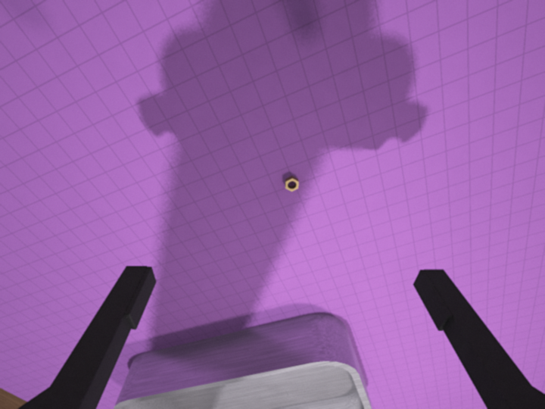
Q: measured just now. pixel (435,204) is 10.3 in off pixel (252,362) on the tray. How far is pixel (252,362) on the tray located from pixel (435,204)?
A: 10.3 in
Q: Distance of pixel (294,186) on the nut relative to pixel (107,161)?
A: 6.3 in
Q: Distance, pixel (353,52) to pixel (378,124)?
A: 2.3 in
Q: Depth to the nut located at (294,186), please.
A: 9.5 in
